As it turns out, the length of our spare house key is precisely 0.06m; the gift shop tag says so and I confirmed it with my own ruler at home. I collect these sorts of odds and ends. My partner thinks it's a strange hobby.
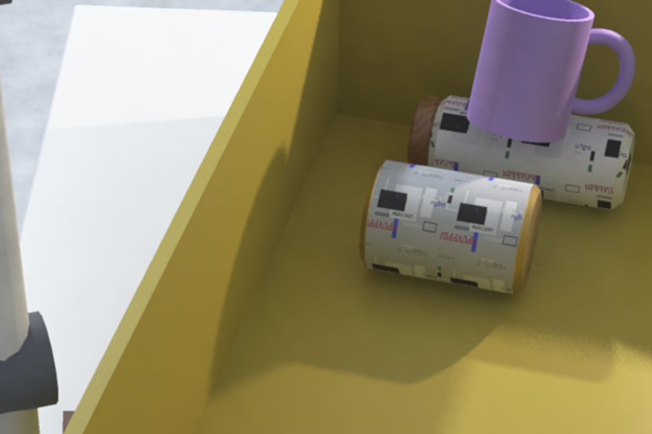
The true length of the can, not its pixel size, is 0.12m.
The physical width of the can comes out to 0.07m.
